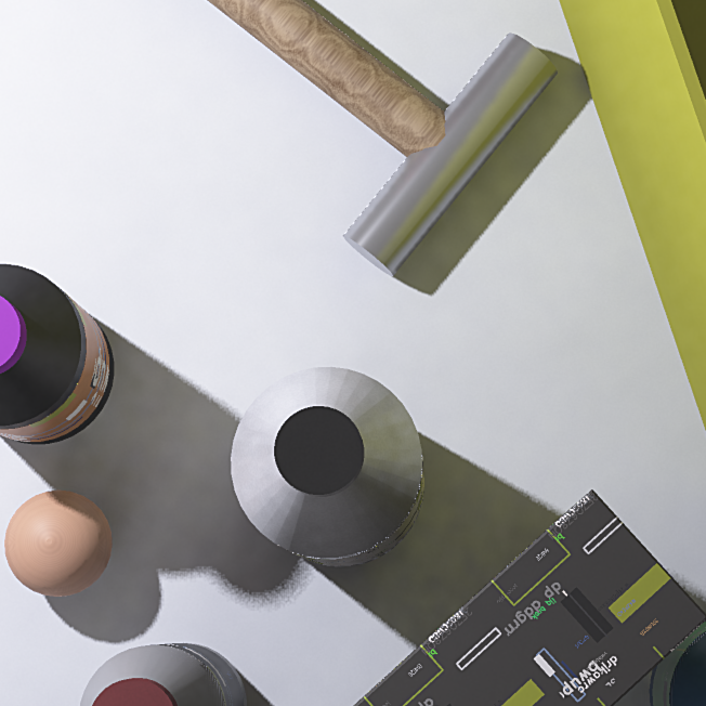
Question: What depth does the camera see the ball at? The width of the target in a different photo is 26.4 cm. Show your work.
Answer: Real size ≈ 4.2 cm
Opposite edges: (4, 543), (112, 543)
Size in the image = 112 - 4 = 108 px
Focal length ≈ 2270 px
Distance = focal length * real size / size in the image = 2270 * 4.2 / 108 = 88.3 cm
